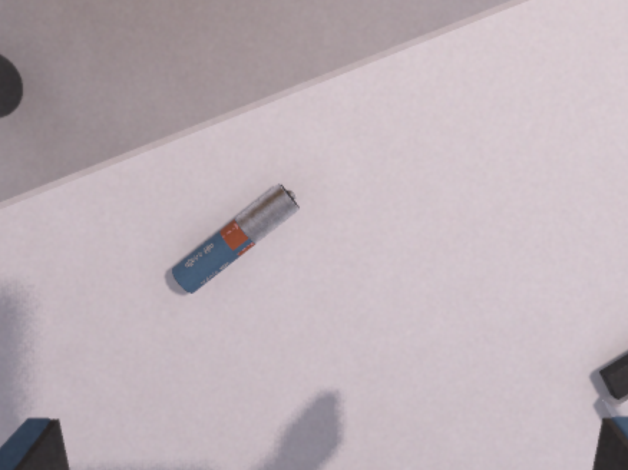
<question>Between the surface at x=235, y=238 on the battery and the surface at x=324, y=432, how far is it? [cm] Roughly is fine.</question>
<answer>8 cm</answer>
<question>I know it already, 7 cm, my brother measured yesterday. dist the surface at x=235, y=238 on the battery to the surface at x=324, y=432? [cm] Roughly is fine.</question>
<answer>7 cm</answer>
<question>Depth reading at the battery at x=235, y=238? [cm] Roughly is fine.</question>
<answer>14 cm</answer>
